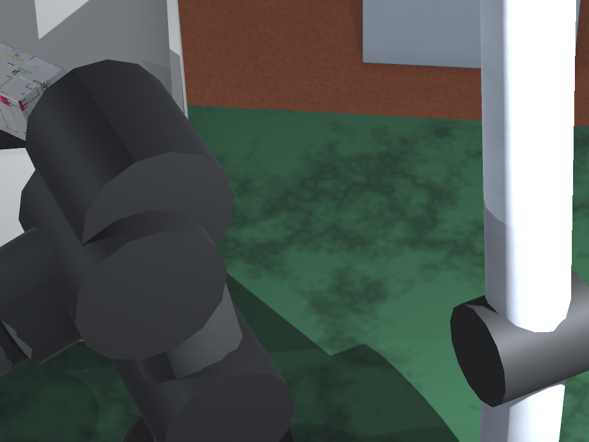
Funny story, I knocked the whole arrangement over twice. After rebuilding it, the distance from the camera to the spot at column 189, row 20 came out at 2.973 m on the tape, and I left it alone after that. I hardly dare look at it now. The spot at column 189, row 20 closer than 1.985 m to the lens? no
